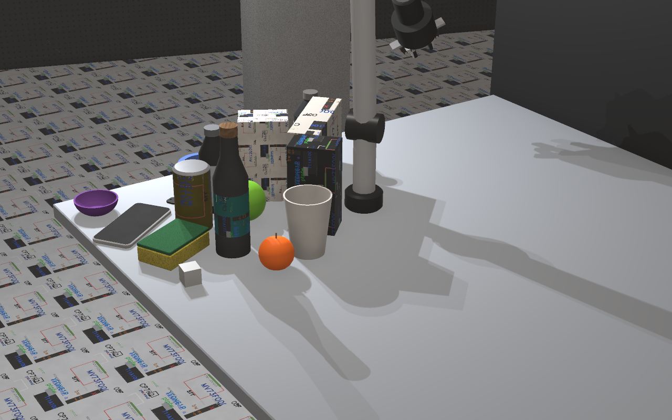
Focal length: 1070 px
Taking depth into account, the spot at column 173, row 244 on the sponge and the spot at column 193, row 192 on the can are 11 cm apart.
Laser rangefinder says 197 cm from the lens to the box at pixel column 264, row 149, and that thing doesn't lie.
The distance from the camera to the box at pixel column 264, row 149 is 197 cm.
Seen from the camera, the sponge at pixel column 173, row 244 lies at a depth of 178 cm.
